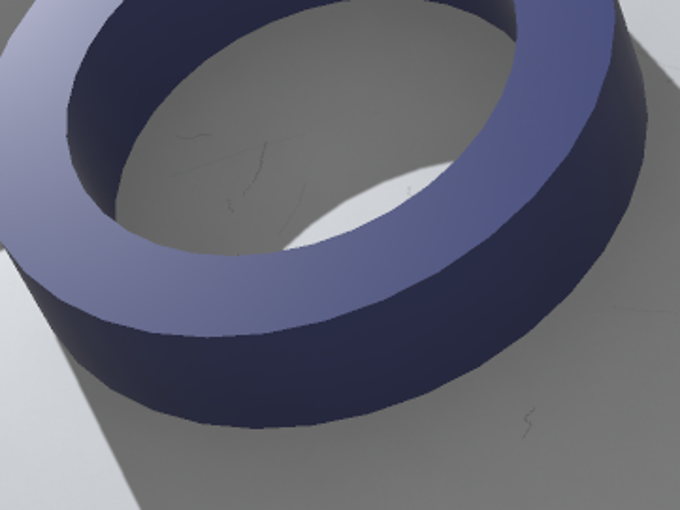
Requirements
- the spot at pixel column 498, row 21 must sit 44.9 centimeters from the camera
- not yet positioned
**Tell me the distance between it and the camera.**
The distance from the camera to the spot at pixel column 498, row 21 is 53.7 centimeters.

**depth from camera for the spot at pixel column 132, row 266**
The spot at pixel column 132, row 266 has a depth from the camera of 49.5 centimeters.

